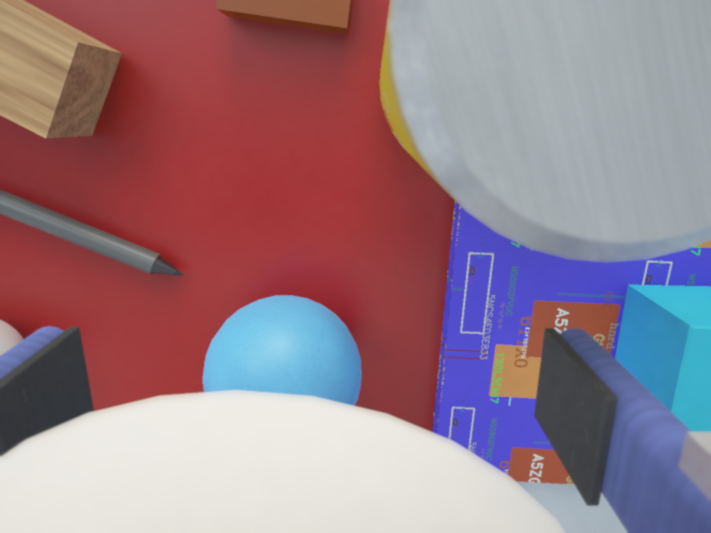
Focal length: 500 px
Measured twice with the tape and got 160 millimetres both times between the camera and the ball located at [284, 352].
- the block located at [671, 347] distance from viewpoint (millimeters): 161
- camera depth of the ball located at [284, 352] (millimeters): 160
